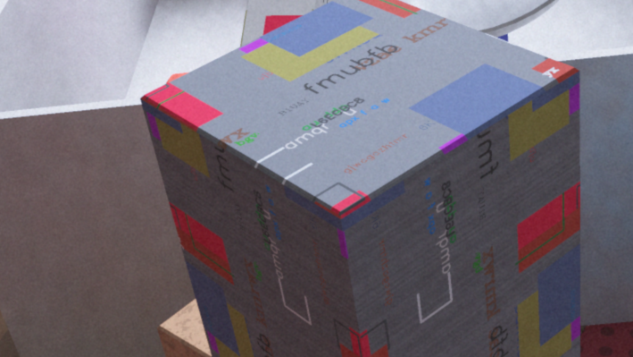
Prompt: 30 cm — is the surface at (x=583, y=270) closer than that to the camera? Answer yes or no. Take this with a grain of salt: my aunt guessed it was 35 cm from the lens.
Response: No.

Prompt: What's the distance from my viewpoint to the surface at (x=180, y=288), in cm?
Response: Roughly 43 cm from the viewpoint.

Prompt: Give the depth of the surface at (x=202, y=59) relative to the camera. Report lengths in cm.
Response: Roughly 66 cm.

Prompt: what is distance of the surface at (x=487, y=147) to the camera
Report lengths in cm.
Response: Maybe 21 cm.

